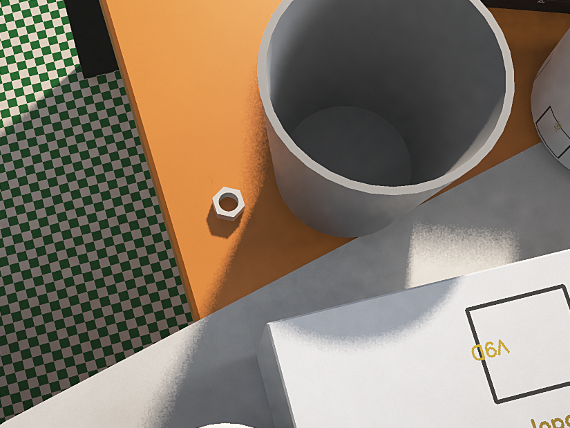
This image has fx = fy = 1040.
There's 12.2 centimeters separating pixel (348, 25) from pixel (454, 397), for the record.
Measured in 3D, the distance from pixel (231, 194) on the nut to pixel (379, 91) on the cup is 6.4 centimeters.
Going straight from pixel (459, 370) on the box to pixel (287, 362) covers 5 centimeters.
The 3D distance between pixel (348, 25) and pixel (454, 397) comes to 12.2 centimeters.
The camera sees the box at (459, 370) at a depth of 30.3 centimeters.
